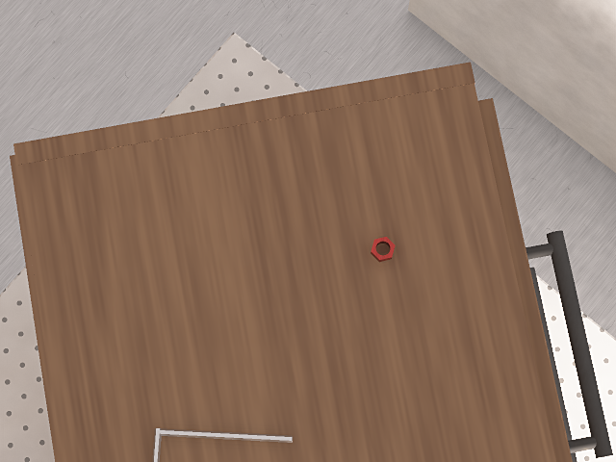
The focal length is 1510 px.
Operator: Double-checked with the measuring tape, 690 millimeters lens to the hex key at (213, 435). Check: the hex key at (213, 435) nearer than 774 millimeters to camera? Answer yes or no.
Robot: yes
